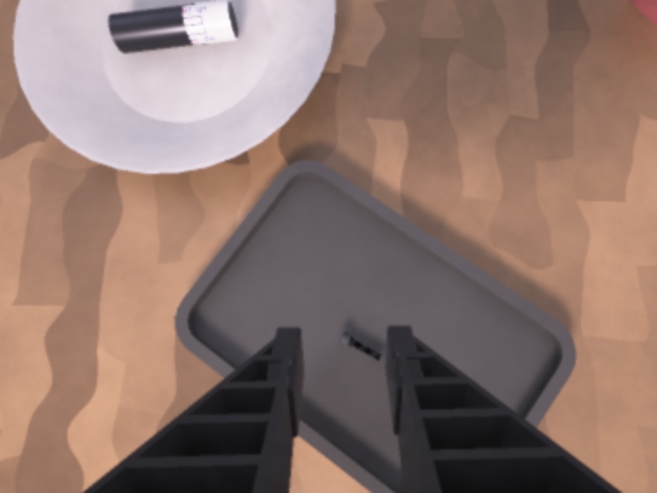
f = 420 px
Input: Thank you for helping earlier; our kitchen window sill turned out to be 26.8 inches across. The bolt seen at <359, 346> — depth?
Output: 8.7 inches
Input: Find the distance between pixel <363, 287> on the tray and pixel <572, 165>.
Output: 5.5 inches
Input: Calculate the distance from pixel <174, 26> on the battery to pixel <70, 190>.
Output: 4.5 inches
